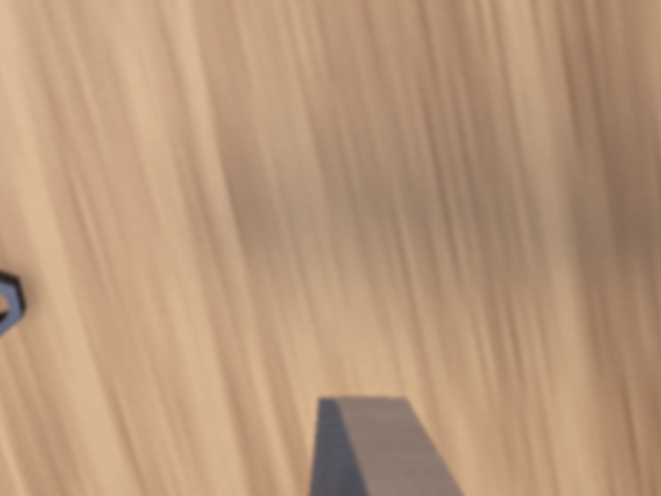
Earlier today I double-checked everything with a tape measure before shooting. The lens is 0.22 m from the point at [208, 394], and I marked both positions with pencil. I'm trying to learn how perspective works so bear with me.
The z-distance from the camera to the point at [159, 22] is 0.193 m.
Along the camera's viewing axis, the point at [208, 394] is 0.22 m out.
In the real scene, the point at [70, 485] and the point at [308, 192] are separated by 0.079 m, point to point.
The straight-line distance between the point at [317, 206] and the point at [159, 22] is 0.045 m.
